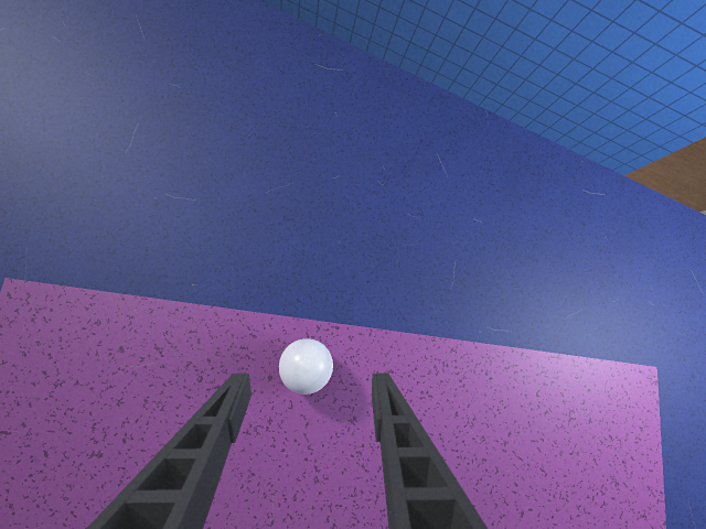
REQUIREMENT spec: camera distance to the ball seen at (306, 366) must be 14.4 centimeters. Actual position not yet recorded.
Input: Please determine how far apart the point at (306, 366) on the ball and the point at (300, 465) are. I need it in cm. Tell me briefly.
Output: They're about 9.2 centimeters apart.
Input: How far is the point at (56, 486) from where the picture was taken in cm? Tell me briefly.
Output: The camera is 26.2 centimeters from the point at (56, 486).
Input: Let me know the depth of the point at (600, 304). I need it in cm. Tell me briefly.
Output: About 37.7 centimeters.
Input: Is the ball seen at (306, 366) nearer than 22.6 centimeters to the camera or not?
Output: Nope
